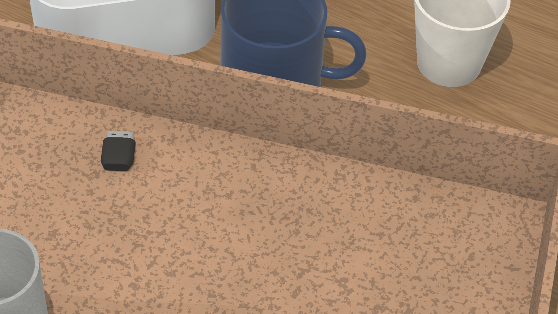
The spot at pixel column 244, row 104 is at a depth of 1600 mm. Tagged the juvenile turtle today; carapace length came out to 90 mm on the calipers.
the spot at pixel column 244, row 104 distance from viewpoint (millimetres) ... 1600
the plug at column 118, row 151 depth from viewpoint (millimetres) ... 1599
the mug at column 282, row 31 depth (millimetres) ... 1723
